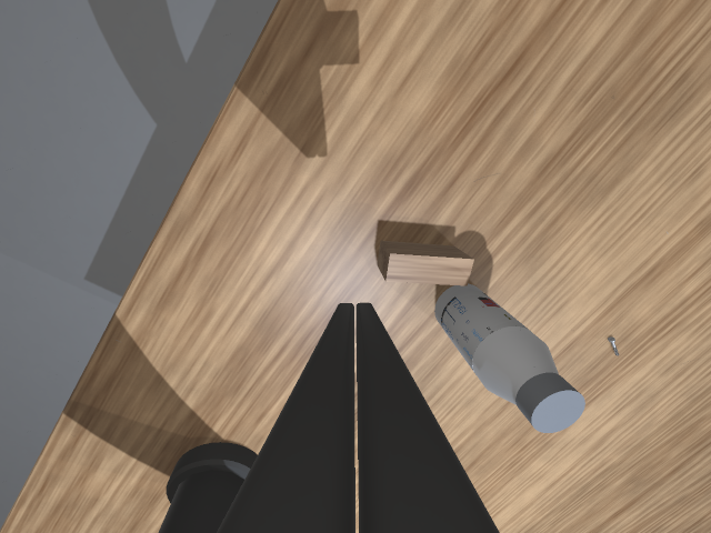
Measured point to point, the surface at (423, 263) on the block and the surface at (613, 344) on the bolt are 247 millimetres apart.
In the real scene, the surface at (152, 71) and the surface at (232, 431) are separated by 1110 millimetres, point to point.
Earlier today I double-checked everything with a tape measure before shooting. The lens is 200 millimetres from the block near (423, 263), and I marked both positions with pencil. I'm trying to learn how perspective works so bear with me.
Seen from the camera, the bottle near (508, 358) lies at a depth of 169 millimetres.
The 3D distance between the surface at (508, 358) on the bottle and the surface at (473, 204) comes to 117 millimetres.
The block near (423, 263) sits 200 millimetres from the camera.
